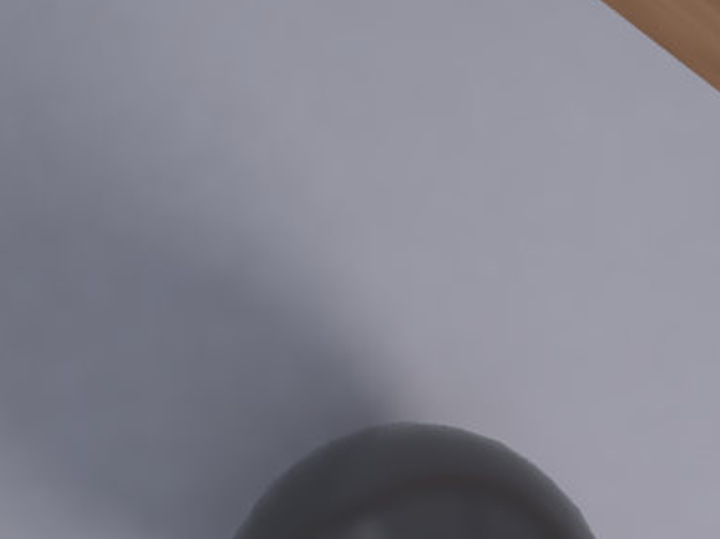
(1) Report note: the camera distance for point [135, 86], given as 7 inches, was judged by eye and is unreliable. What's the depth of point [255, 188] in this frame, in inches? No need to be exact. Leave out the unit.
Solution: 6
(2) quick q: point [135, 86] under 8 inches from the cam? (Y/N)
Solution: Y.
